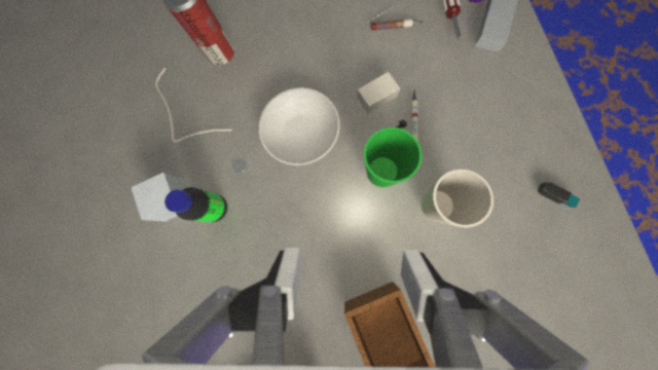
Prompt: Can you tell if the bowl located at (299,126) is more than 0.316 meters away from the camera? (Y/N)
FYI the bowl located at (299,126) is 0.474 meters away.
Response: Y

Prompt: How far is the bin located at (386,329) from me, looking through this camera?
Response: 0.41 meters

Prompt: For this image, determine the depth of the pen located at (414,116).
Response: 0.458 meters

